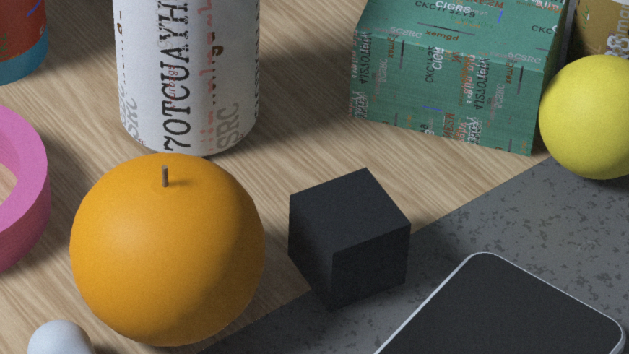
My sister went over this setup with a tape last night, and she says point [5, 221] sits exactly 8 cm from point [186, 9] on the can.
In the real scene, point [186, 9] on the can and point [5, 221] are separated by 8 cm, point to point.
